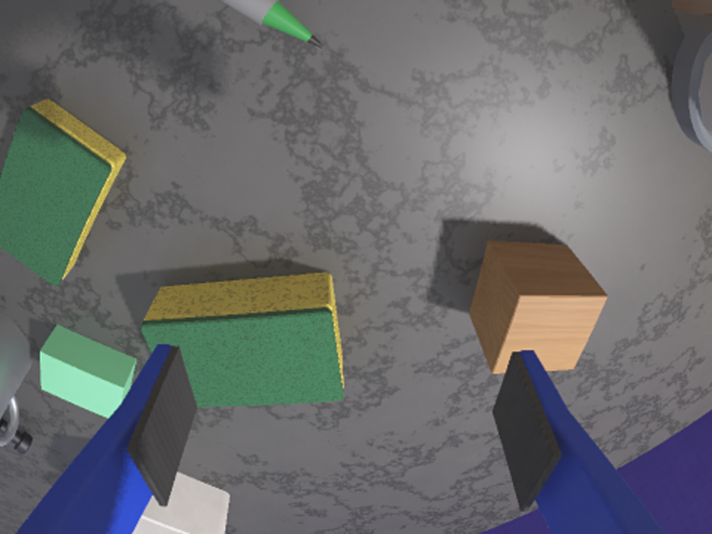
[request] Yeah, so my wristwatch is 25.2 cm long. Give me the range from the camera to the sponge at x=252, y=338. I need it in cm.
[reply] 23.9
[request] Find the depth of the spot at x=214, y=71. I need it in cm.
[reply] 19.8
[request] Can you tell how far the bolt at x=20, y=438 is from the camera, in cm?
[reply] 34.6
